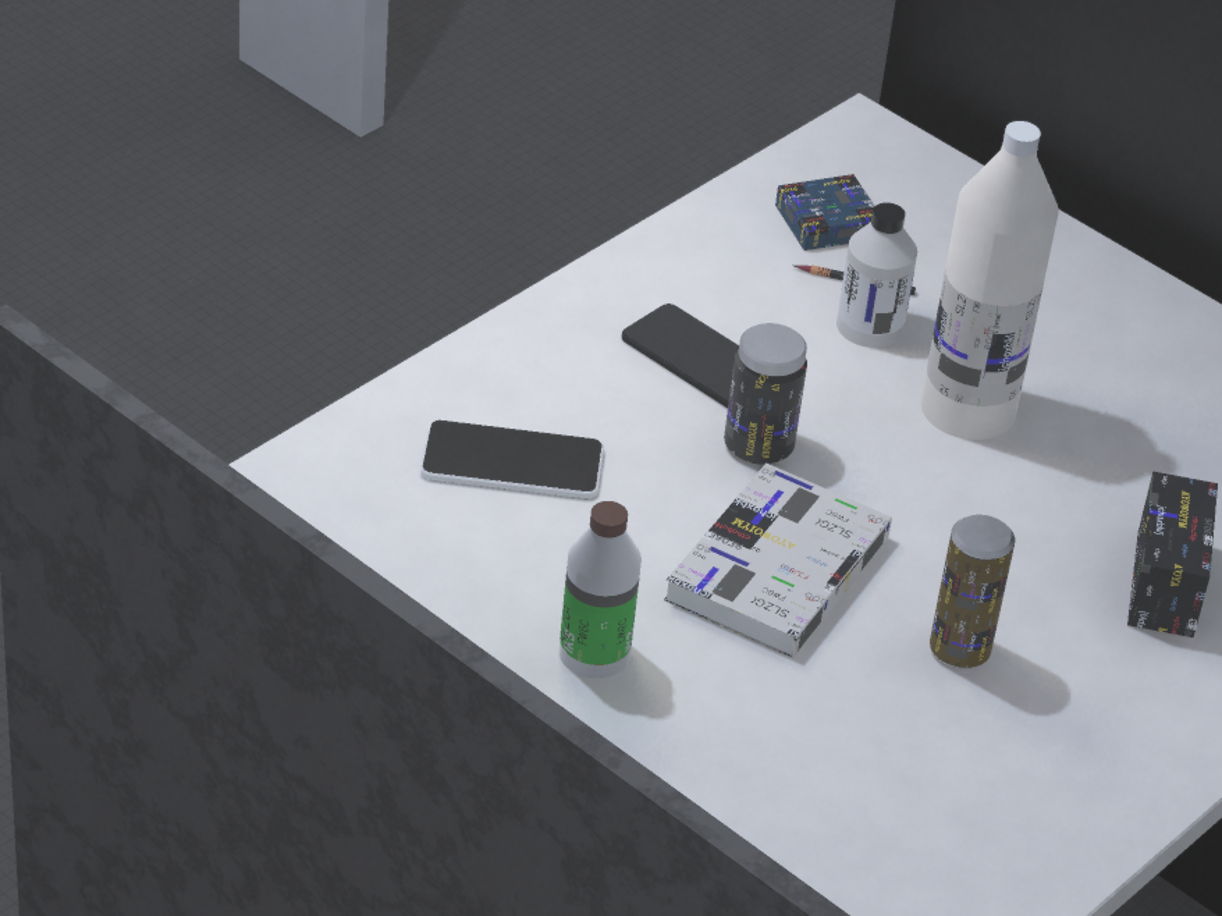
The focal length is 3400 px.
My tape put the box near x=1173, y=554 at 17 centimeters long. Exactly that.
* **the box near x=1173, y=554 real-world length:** 17 centimeters
